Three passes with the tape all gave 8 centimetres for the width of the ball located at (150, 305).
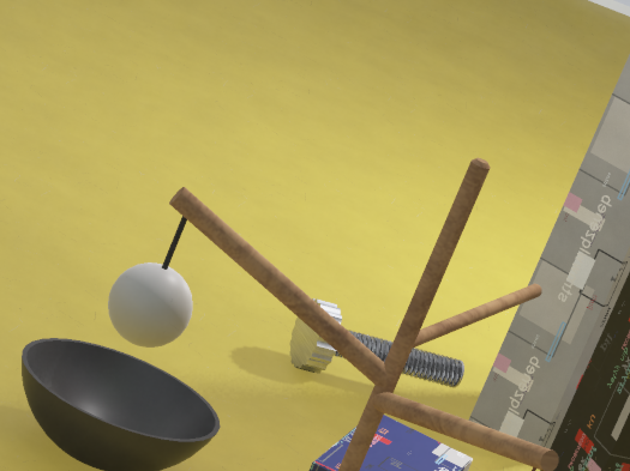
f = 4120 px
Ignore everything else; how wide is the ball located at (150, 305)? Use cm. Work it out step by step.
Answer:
Physical size ≈ 8.0 cm (from the question)
There's nothing to calculate: the width is 8.0 cm.
